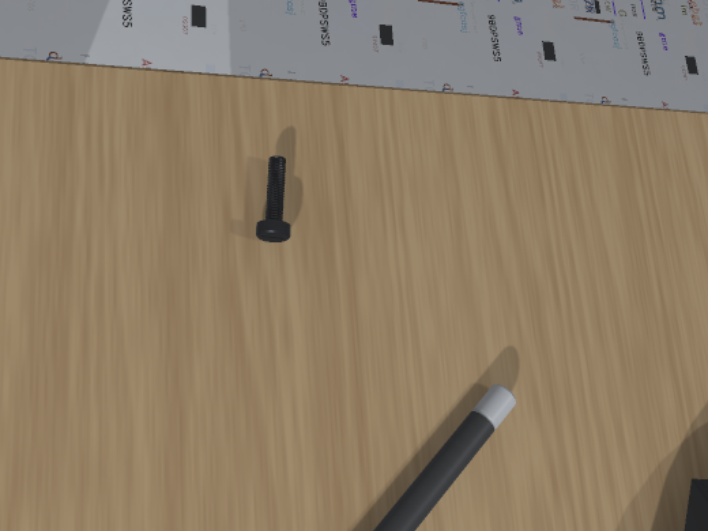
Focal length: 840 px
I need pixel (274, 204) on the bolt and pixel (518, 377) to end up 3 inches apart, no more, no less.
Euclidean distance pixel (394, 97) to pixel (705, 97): 59 inches
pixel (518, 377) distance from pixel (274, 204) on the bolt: 4 inches
